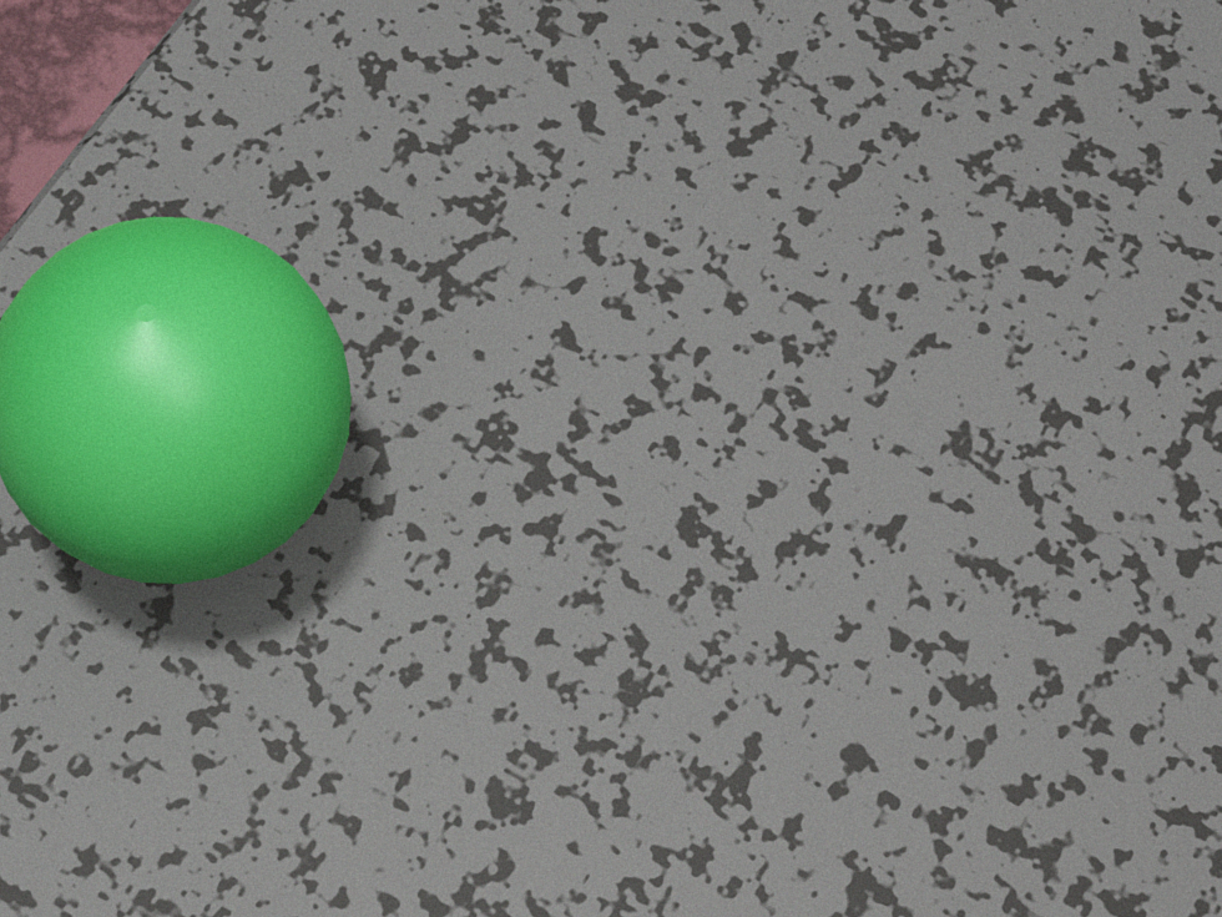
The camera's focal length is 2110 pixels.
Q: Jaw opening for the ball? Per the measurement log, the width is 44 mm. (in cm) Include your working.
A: True size = 4.4 cm (as stated)
So the width is 4.4 cm.
